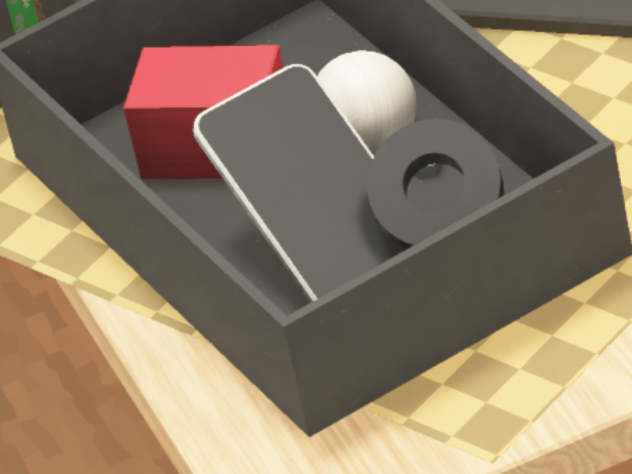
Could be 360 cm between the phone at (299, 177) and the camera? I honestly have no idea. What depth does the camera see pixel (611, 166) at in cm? approx. 256 cm
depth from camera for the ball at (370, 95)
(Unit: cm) approx. 265 cm
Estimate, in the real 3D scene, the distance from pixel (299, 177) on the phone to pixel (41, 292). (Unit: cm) approx. 153 cm
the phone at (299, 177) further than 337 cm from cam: nope
